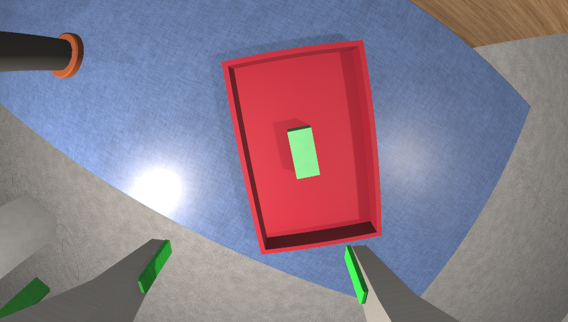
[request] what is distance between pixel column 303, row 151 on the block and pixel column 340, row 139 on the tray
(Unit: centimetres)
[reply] 6.9
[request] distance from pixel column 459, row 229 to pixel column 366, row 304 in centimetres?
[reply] 50.8
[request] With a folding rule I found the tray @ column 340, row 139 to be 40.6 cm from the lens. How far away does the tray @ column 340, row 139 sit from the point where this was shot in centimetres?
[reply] 40.6
